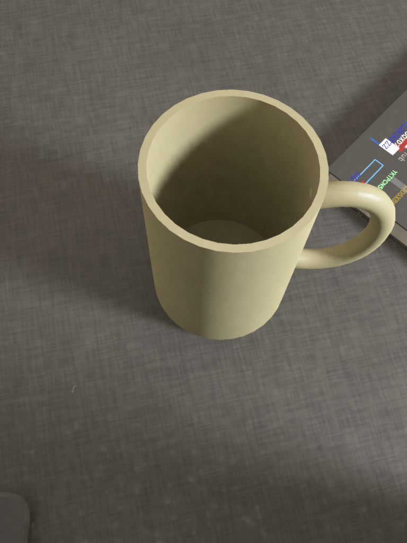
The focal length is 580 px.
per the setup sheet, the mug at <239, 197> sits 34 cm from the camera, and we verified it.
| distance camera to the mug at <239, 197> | 34 cm. |
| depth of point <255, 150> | 29 cm. |
